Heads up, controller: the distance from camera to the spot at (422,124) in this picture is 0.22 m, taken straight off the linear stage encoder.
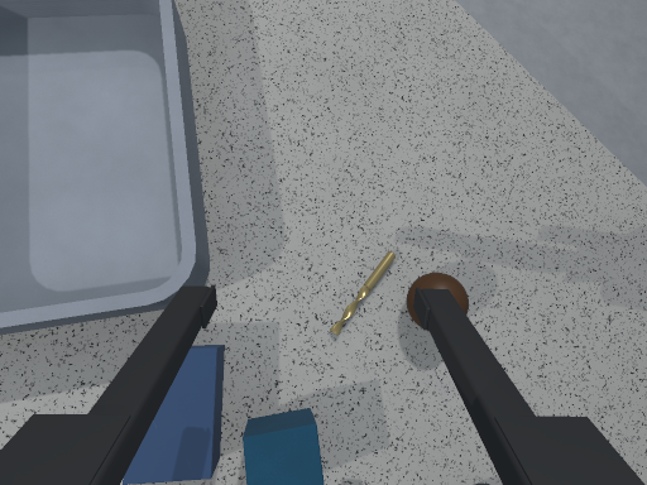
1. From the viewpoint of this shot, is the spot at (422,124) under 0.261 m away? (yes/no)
Yes.
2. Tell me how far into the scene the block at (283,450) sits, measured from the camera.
Around 0.144 m.
